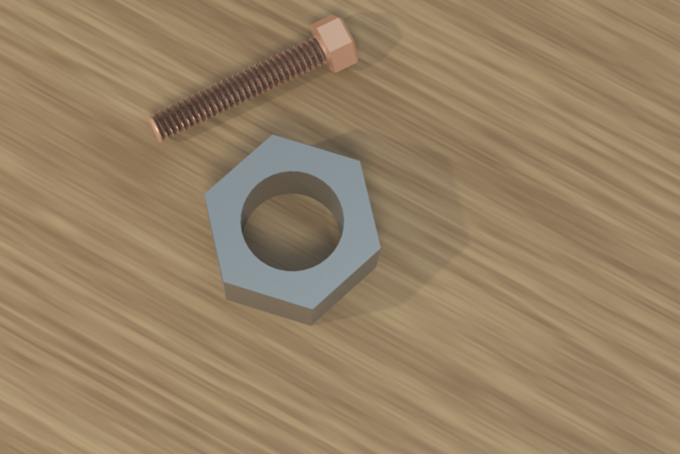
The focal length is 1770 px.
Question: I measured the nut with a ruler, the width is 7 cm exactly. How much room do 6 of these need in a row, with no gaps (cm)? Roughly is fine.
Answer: 42 cm

